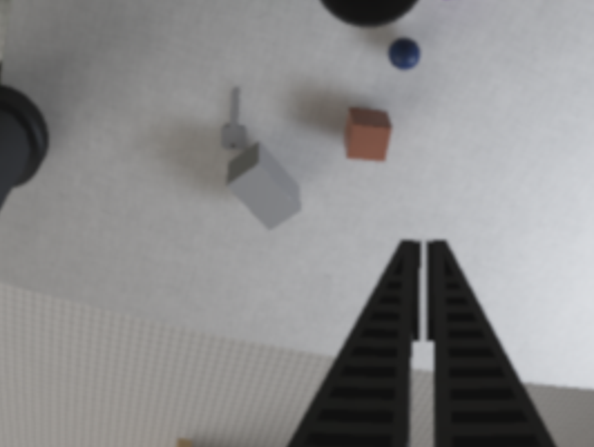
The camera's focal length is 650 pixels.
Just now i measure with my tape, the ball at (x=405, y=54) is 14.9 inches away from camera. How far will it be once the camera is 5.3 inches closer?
That would be 9.6 inches.

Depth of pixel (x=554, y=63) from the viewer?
Depth: 15.9 inches.

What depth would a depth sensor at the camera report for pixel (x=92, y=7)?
That's 14.8 inches.

